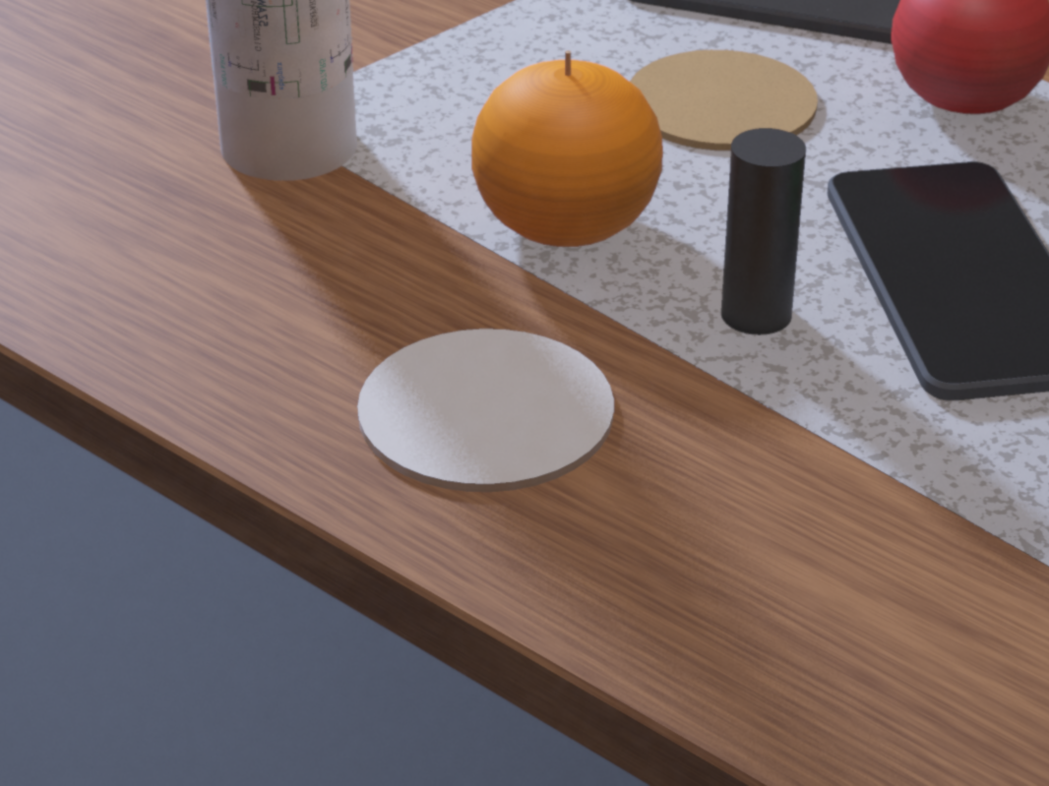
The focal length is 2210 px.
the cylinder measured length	0.082 m
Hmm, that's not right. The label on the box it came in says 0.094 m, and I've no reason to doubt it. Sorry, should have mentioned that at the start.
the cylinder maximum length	0.094 m
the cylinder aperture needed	0.031 m
